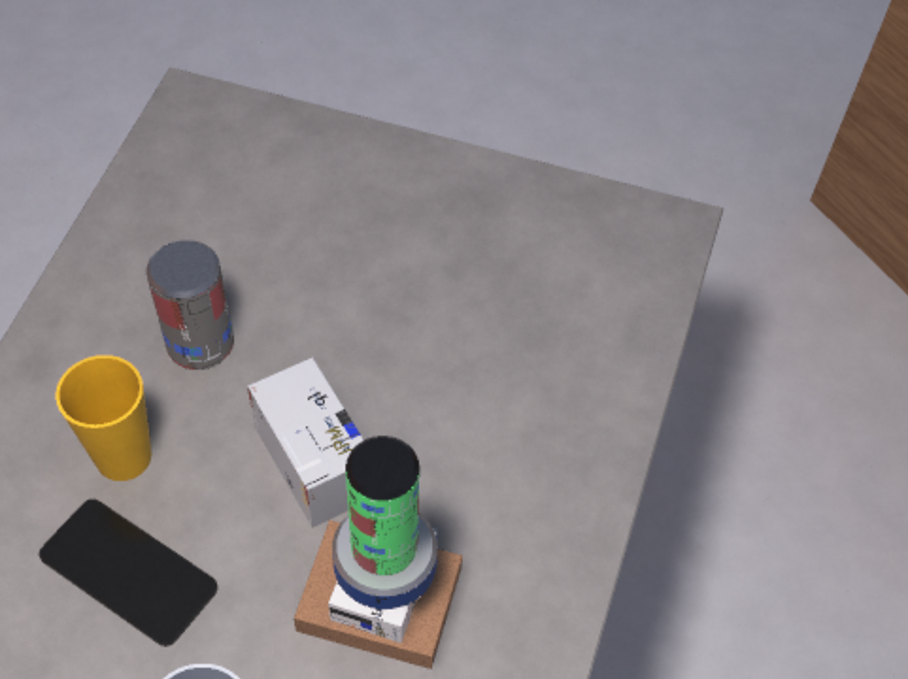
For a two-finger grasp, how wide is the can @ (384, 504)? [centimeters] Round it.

Approximately 5 cm

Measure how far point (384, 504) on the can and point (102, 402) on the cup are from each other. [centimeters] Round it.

Approximately 36 cm

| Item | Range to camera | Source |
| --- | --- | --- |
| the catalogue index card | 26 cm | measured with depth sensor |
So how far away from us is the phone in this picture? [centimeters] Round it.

Approximately 113 cm

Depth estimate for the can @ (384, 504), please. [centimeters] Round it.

Approximately 92 cm

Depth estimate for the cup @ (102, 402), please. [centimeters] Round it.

Approximately 116 cm

